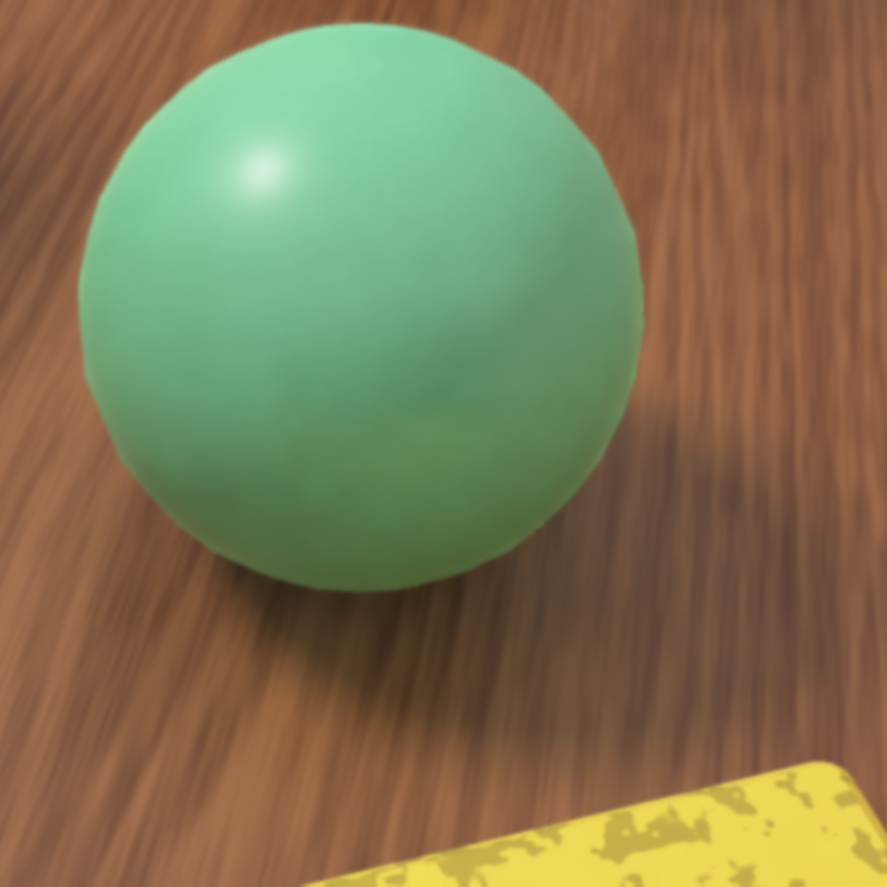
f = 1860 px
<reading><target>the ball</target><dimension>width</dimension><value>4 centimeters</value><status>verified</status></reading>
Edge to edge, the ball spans 4 centimeters.
